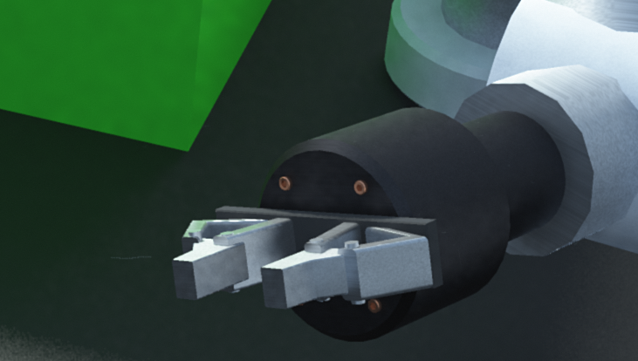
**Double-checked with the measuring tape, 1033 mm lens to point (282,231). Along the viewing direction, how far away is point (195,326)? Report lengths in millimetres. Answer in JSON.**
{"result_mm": 1259}

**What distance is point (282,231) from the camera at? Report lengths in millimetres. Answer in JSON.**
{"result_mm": 1033}

